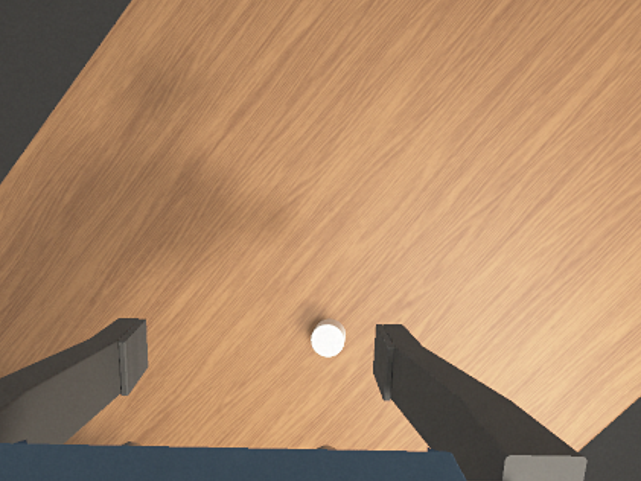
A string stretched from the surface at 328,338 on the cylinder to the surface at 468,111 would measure 24.6 centimetres.
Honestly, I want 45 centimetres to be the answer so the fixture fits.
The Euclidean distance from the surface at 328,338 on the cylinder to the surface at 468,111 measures 24.6 centimetres.
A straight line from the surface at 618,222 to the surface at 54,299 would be 56.7 centimetres long.
